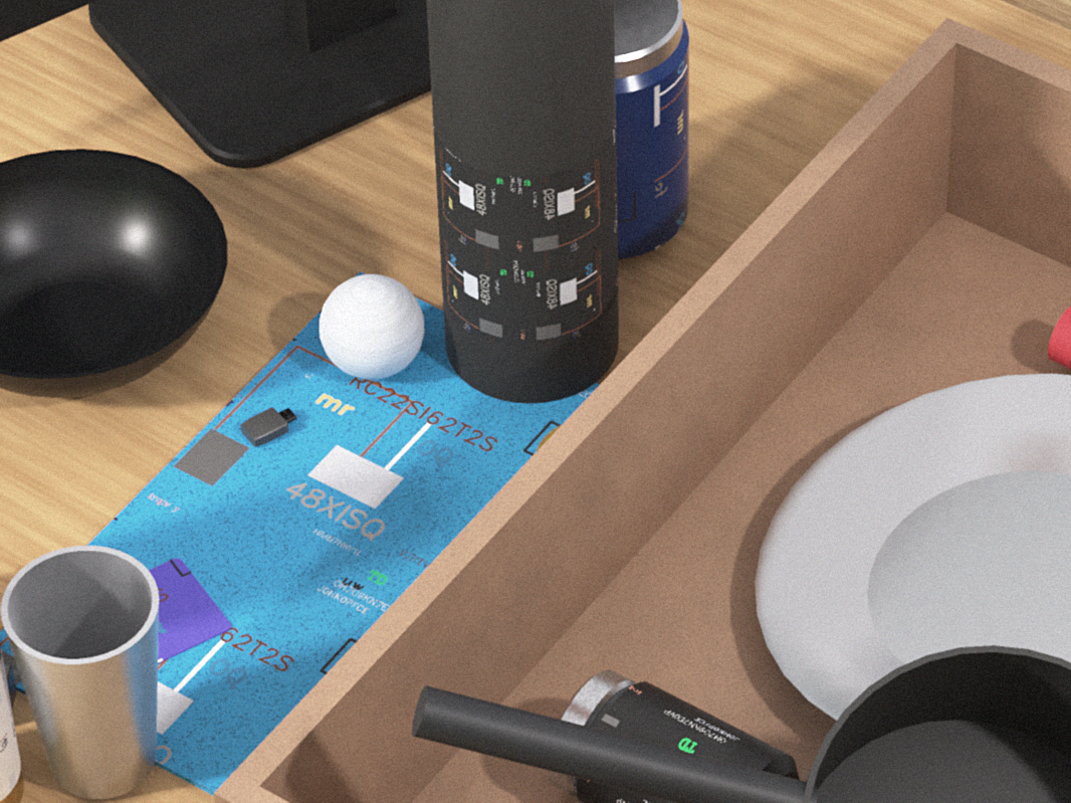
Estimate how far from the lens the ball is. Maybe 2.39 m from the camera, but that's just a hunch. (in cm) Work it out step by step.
Physical size ≈ 5.1 cm
Opposite edges: (319, 327), (423, 327)
Size in pixels = 423 - 319 = 104 px
Focal length ≈ 4390 px
Distance from the camera = focal length * physical size / size in pixels = 4390 * 5.1 / 104 = 215.3 cm
